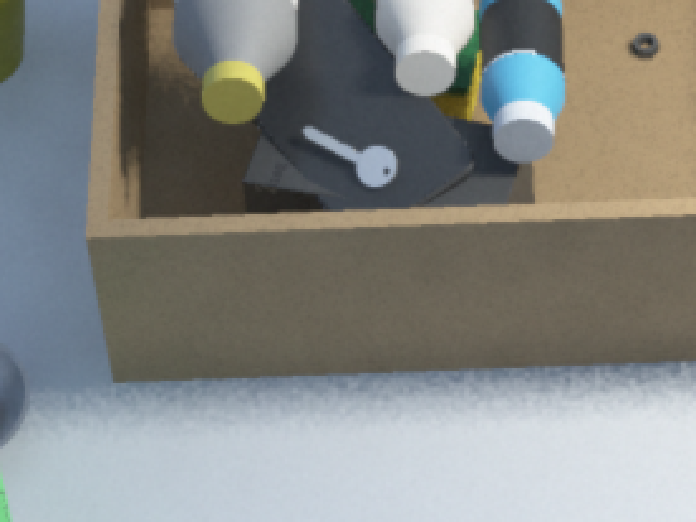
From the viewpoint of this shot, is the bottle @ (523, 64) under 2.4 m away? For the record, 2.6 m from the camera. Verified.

No

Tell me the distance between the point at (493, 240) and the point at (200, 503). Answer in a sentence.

In the real scene, the point at (493, 240) and the point at (200, 503) are separated by 0.3 m, point to point.

